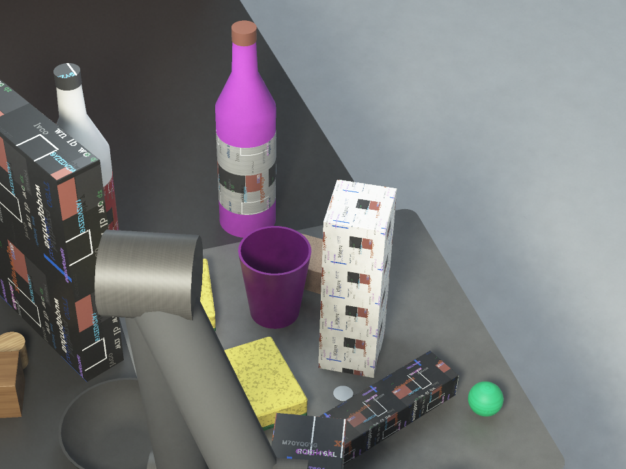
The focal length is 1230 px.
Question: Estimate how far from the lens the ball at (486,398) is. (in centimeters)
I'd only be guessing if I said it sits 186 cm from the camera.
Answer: 138

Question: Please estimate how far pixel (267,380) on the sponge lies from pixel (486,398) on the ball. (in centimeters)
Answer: 25

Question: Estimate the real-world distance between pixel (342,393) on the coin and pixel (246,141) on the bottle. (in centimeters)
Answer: 34

